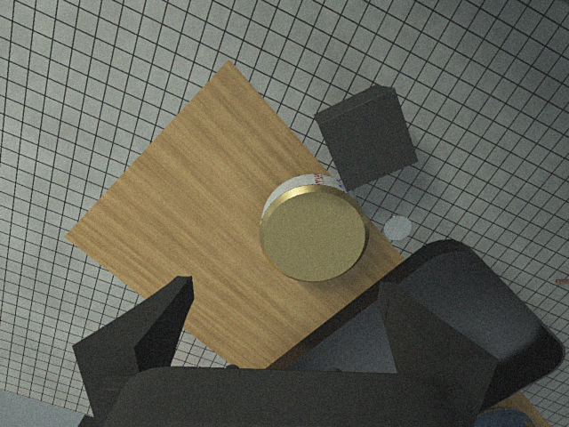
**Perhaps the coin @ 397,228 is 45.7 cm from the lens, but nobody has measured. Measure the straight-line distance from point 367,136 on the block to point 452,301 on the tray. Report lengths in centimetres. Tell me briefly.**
Straight line: 19.9 cm.

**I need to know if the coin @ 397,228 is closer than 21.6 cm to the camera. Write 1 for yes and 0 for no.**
0

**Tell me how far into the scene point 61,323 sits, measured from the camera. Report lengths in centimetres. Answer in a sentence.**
I'd estimate 33.2 cm.

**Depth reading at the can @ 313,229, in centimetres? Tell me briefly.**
Somewhere near 24.2 cm.

